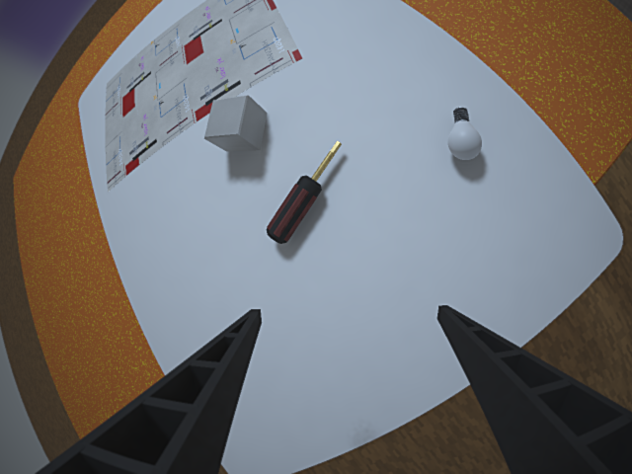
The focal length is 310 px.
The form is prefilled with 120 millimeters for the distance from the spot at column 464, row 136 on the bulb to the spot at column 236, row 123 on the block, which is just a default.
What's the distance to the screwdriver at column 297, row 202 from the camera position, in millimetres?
233 millimeters.
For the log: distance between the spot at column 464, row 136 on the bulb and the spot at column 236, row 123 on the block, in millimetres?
It comes to 176 millimeters.
